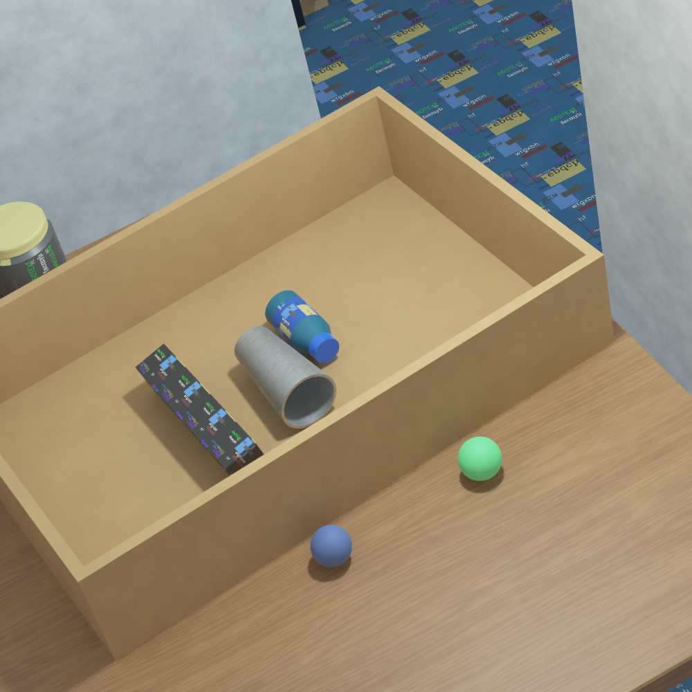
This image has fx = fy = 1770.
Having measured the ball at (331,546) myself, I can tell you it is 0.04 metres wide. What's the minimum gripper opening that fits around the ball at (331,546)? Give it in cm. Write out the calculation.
Actual span: about 4.0 cm, as given
There's nothing to calculate: the width is 4.0 cm.
